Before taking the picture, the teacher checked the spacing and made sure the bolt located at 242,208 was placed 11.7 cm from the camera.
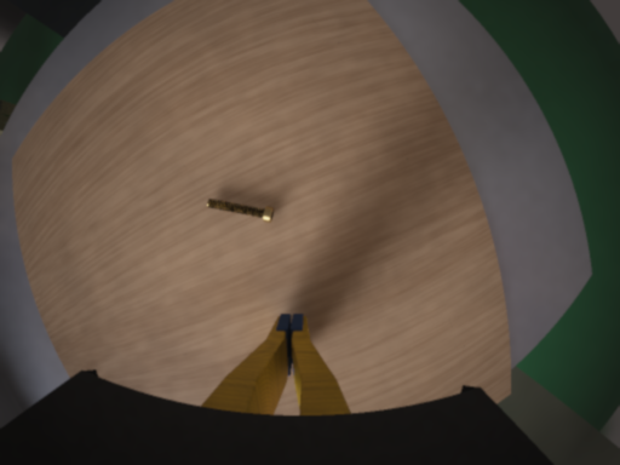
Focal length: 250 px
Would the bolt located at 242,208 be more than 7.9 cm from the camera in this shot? yes
